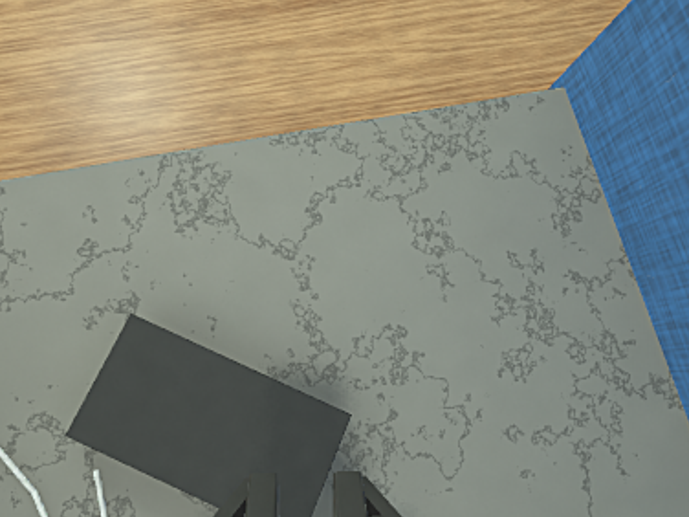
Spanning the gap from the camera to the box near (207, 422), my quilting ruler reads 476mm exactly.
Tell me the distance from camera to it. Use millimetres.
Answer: 476
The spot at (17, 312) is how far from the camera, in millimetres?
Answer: 507
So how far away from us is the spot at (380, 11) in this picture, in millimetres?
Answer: 1587
